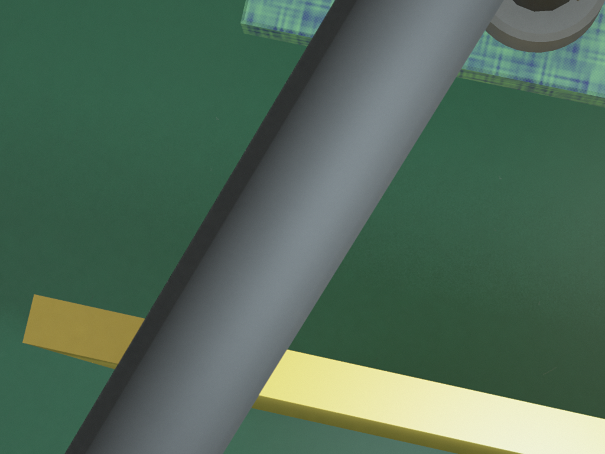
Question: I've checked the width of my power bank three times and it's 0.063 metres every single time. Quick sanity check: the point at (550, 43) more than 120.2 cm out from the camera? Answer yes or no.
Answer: no

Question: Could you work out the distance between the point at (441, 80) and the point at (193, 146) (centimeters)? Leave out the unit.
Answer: 119.7

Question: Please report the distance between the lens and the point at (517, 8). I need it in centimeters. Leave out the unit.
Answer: 99.6

